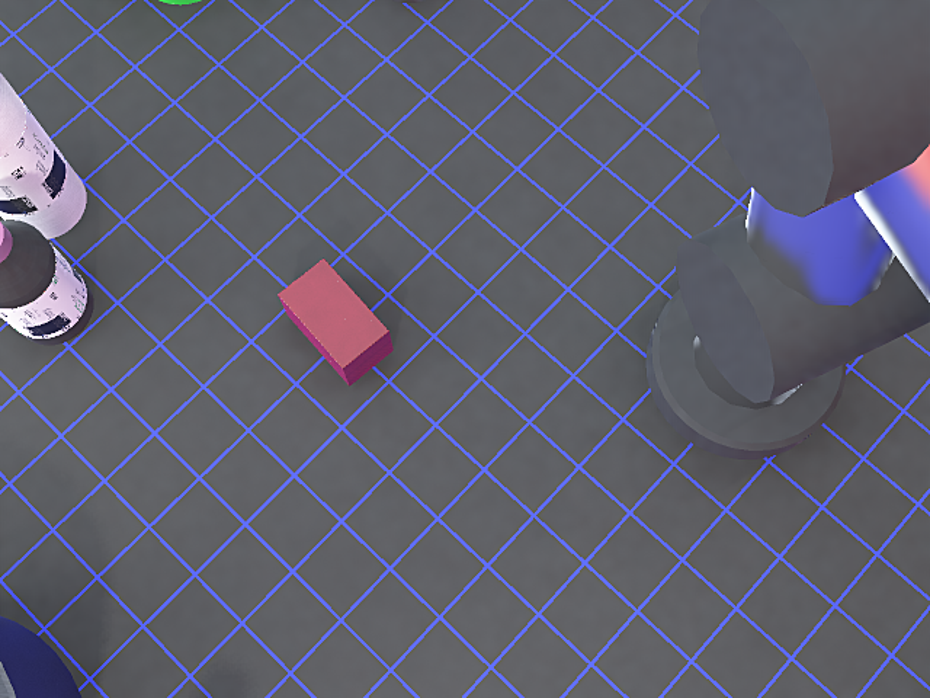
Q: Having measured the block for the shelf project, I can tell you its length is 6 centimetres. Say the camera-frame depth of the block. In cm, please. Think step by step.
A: Actual size = 6.0 cm, as given
Edges: (299, 278), (374, 364)
Size in the image = √((374 − 299)² + (364 − 278)²) = 114 px
Focal length ≈ 1100 px
Depth = focal length × actual size / size in the image = 1100 × 6.0 / 114 = 57.9 cm
